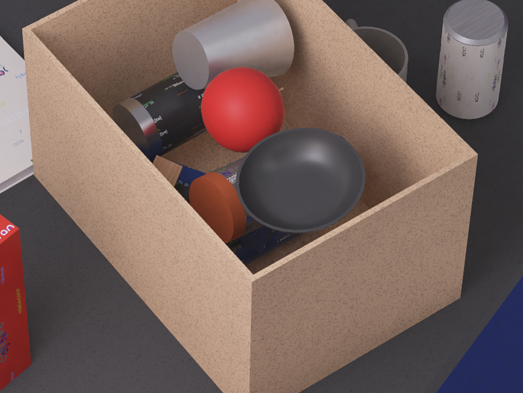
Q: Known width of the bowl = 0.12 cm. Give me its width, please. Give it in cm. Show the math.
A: 0.12 cm can't be right, so I'll go by the picture.
Distance ~ 252.6 cm
Edge pixels: (236, 180), (365, 180)
Apparent span = 365 - 236 = 129 px
Focal length ~ 2680 px
Real span = distance * apparent span / focal length = 252.6 * 129 / 2680 = 12.2 cm
